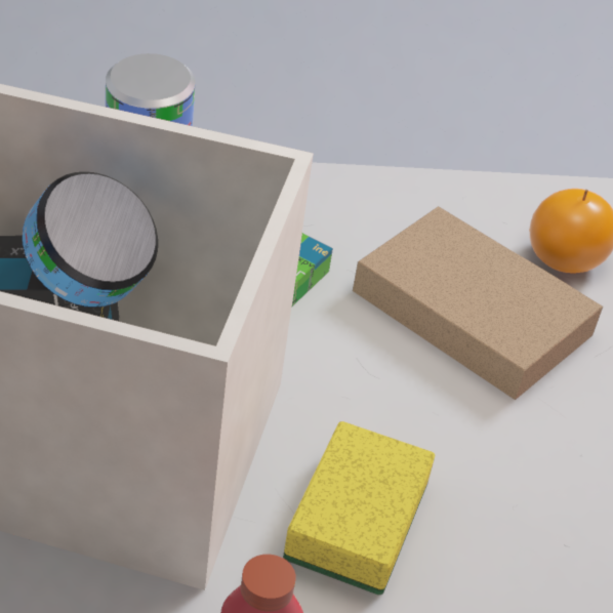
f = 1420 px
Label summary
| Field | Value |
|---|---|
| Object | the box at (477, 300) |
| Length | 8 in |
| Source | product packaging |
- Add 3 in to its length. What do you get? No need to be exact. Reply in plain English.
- That would be 11 in.
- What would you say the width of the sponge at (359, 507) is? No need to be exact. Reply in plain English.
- 3 in
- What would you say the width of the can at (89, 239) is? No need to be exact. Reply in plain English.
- 4 in wide.
